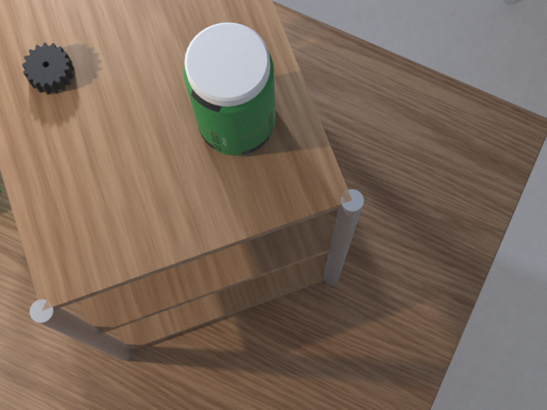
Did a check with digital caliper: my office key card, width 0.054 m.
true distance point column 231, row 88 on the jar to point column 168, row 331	0.553 m
